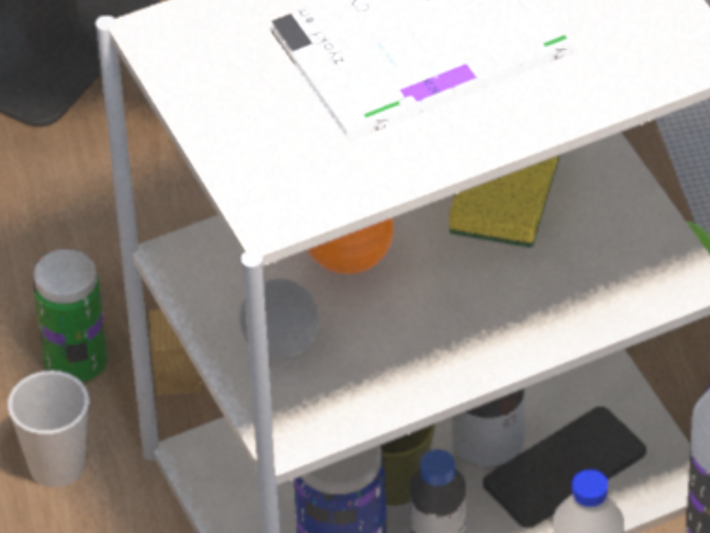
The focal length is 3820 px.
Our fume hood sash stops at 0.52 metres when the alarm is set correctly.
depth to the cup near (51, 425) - 3.49 metres
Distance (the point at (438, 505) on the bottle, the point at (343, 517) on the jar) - 0.09 metres
